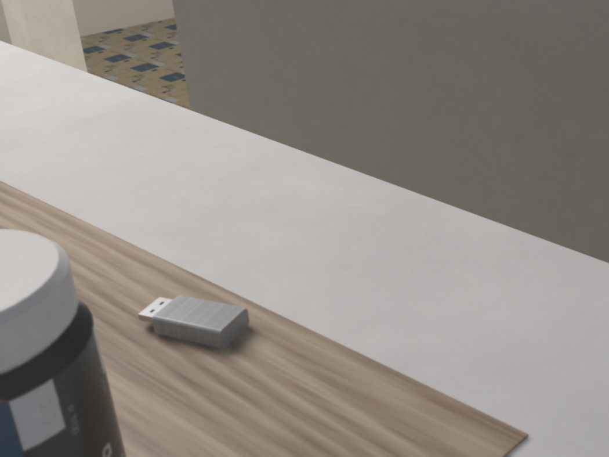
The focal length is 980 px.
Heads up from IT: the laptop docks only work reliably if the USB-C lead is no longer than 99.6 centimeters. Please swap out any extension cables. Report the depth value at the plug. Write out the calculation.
True span: about 4.3 cm
Edge pixels: (143, 310), (243, 330)
Span in pixels = sqrt((243 - 143)^2 + (330 - 310)^2) = 102 px
Distance = focal length * true span / span in pixels = 980 * 4.3 / 102 = 41.3 cm
